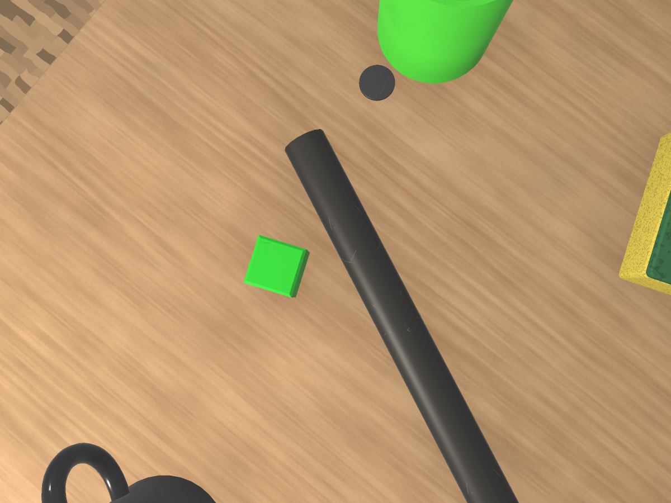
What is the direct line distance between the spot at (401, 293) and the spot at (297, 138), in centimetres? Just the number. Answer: 10.3
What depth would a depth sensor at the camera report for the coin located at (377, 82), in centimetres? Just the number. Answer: 34
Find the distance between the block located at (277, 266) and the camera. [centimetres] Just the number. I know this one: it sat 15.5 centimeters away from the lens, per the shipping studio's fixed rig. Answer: 15.5
